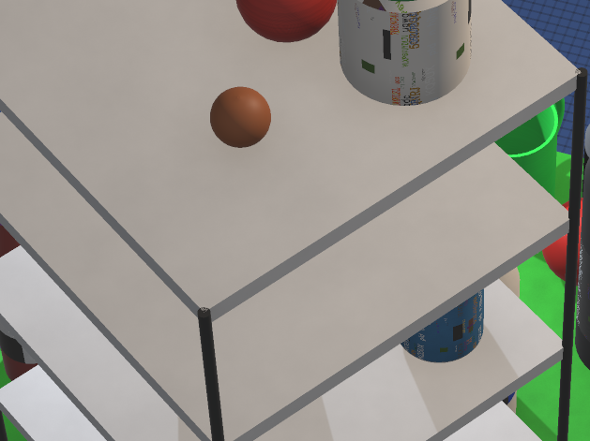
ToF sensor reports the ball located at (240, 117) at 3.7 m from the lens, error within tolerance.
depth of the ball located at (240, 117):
3.7 m
